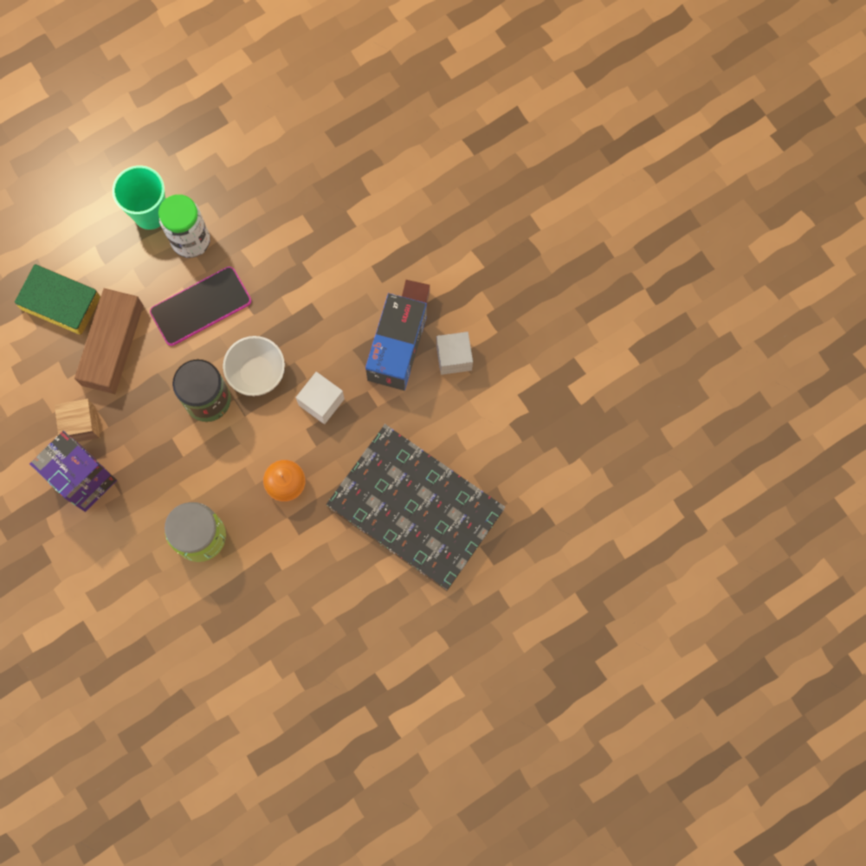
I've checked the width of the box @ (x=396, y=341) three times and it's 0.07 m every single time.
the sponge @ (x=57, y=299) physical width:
0.08 m.
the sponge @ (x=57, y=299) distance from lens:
2.15 m.
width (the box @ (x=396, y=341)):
0.07 m.
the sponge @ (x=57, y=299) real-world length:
0.12 m.
